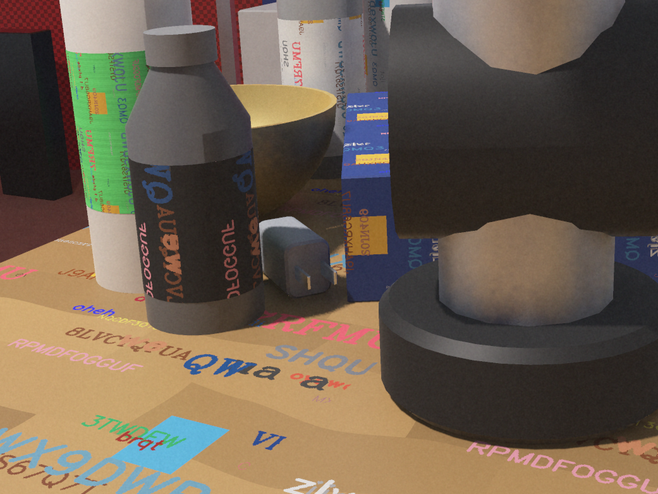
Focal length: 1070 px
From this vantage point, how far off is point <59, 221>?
3497 mm.
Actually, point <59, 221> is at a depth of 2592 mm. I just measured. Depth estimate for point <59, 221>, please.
2592 mm.
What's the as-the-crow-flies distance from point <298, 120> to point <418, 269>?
133 mm.
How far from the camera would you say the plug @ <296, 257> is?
364 mm.
